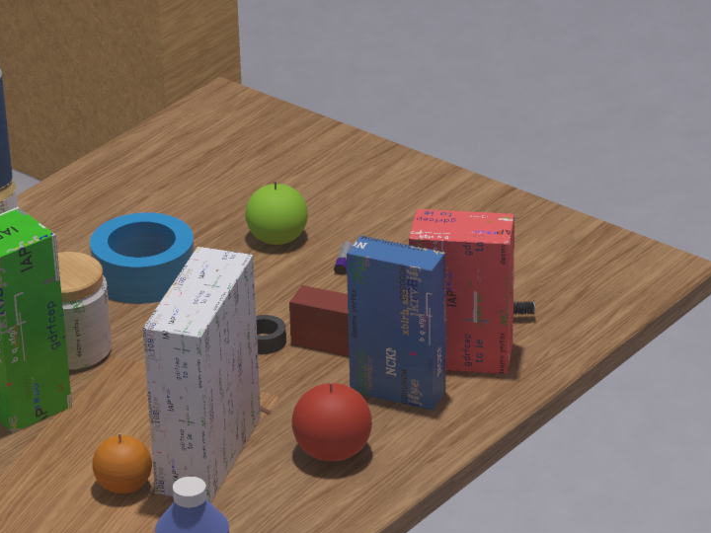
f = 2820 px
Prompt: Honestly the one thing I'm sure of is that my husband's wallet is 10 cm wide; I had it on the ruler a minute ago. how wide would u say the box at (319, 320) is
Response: Around 6 cm across.

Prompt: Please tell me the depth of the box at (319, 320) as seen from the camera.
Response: Depth: 299 cm.

